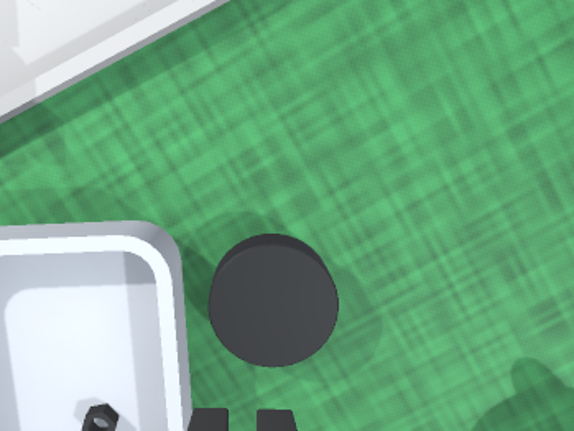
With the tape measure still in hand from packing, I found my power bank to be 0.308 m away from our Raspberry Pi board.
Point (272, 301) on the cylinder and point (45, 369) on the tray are 0.126 m apart.
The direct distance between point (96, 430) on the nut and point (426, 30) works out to 0.256 m.
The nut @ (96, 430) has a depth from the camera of 0.255 m.
